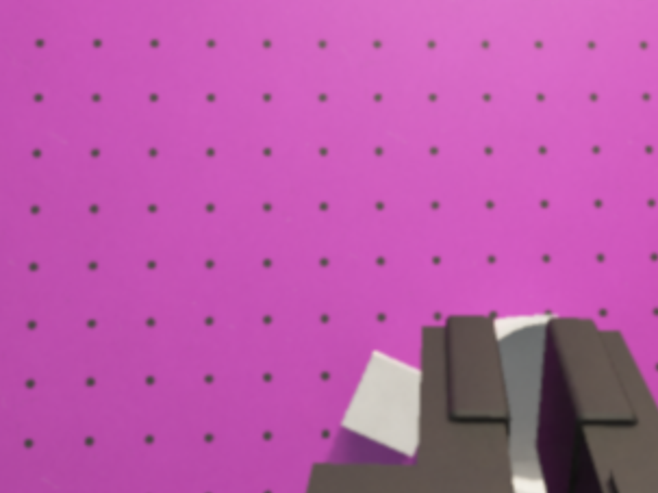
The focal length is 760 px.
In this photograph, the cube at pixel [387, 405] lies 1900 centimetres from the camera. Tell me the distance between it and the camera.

It looks closer to 39.7 centimetres, so I'd double-check that 1900 centimetres.

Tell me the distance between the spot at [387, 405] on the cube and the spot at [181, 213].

That's roughly 16.4 centimetres.

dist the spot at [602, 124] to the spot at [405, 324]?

That's roughly 17 centimetres.

